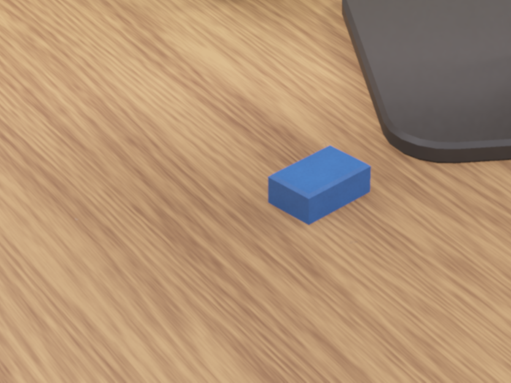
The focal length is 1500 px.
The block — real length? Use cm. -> Roughly 3.8 cm
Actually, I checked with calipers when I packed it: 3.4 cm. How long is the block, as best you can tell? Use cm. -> 3.4 cm
